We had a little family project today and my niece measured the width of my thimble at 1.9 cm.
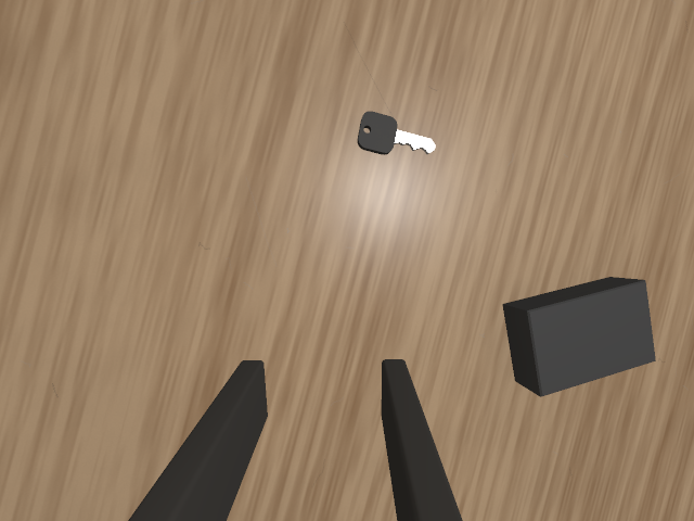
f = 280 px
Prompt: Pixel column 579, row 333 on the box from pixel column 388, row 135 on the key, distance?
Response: Roughly 15 cm.

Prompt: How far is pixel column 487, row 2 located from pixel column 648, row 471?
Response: My estimate is 31.6 cm.

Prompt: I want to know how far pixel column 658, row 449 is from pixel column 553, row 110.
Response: Estimated: 23.7 cm.

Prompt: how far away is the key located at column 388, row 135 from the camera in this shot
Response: The depth is 14.9 cm.

